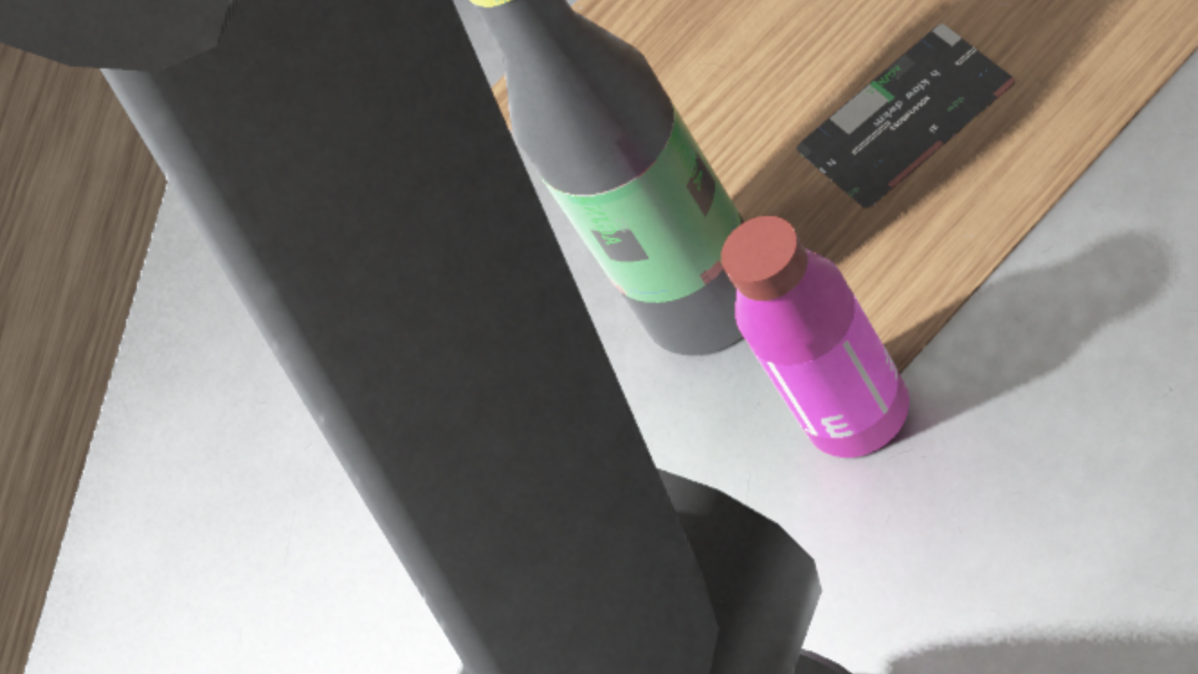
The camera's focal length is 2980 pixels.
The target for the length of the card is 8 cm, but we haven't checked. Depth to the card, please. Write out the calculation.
Physical size ≈ 8.5 cm
Edge pixels: (830, 178), (978, 52)
Size in pixels = √((978 − 830)² + (178 − 52)²) = 194 px
Depth = focal length × physical size ÷ size in pixels = 2980 × 8.5 ÷ 194 = 130.6 cm
